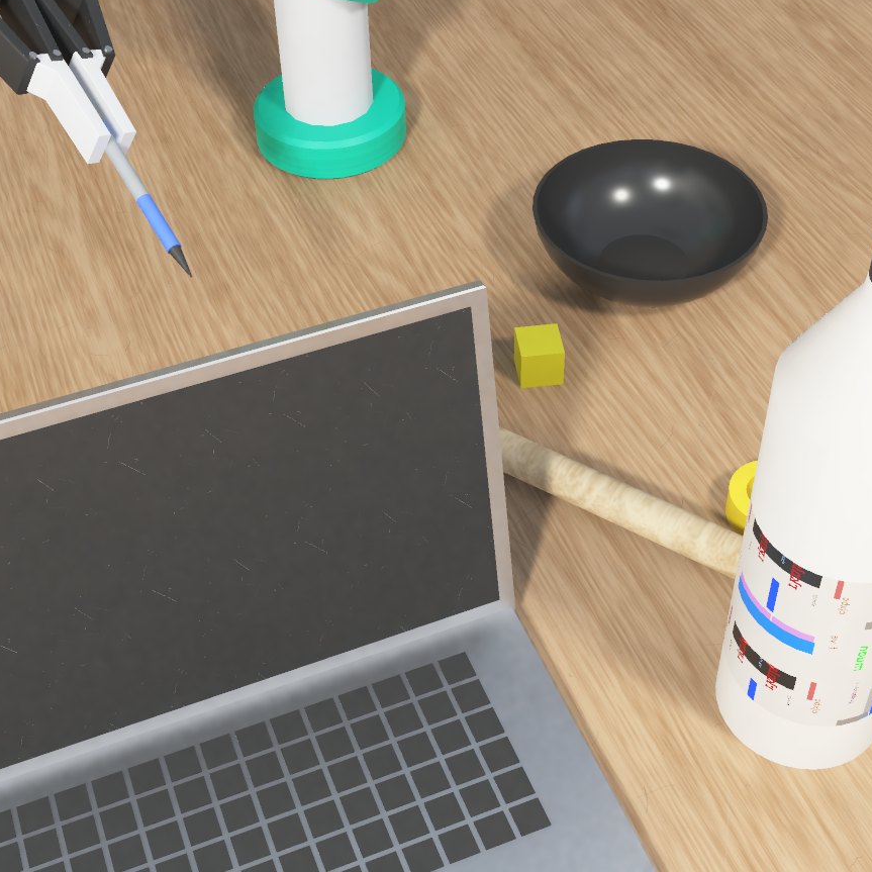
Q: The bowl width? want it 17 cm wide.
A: Roughly 15.7 cm.
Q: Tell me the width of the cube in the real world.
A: Roughly 3.2 cm.
